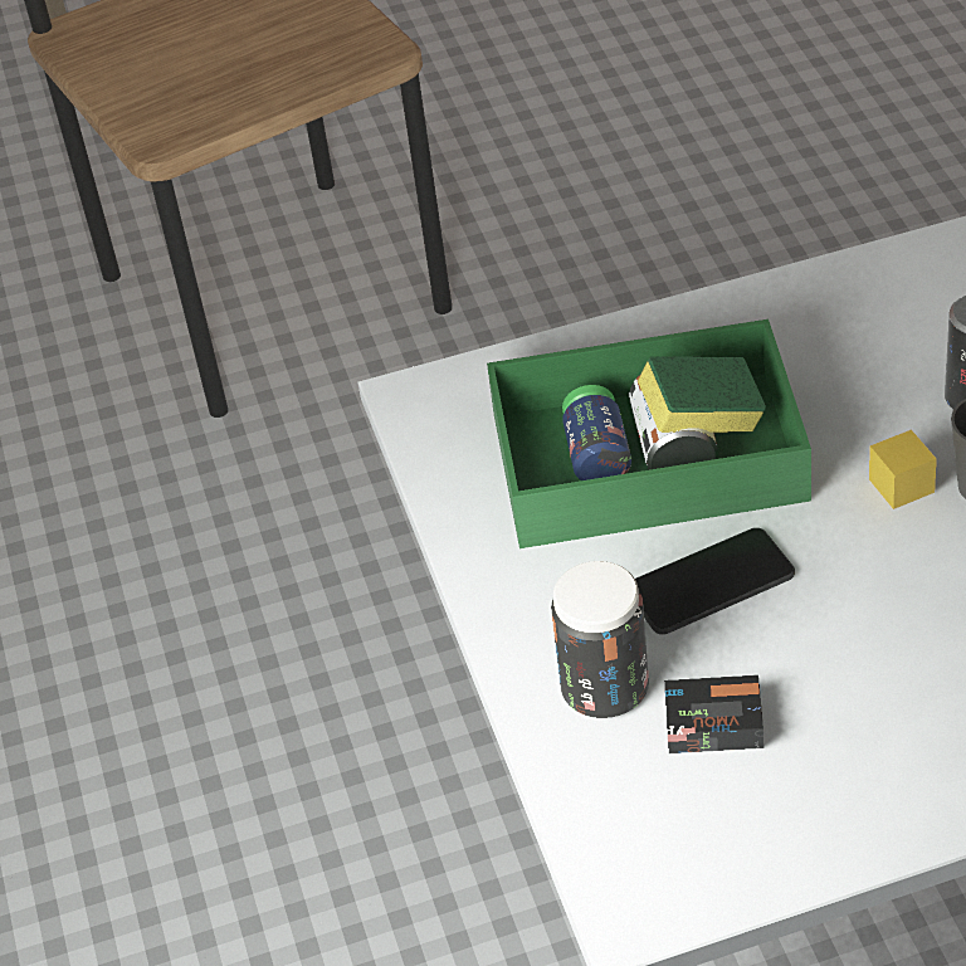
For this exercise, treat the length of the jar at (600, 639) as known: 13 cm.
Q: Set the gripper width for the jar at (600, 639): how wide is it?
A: 7 cm
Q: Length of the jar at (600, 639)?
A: That's given as 13 cm.
